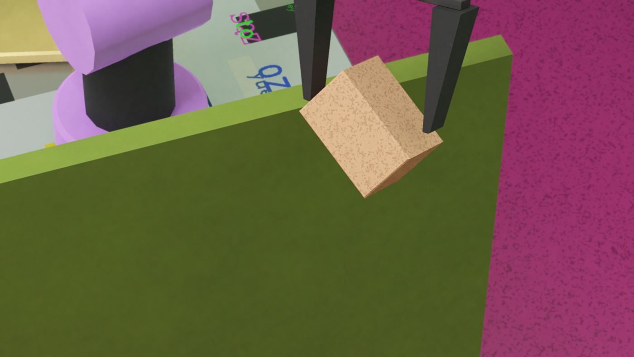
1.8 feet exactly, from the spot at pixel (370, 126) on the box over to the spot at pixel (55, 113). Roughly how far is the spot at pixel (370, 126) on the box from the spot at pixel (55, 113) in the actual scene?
1.8 feet
